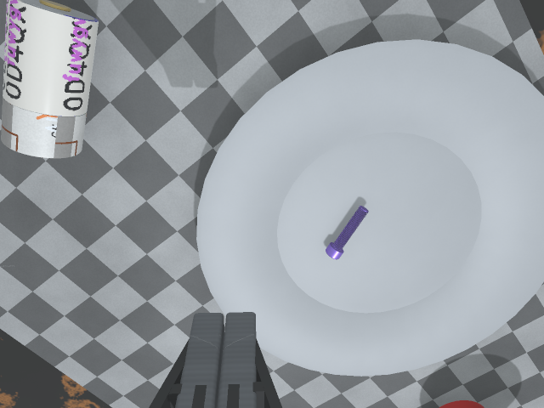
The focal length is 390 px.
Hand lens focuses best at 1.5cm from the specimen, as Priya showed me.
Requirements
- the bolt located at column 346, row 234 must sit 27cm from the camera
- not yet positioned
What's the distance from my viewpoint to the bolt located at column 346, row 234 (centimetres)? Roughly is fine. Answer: 22
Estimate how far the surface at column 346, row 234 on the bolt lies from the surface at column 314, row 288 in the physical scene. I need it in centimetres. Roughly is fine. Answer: 4
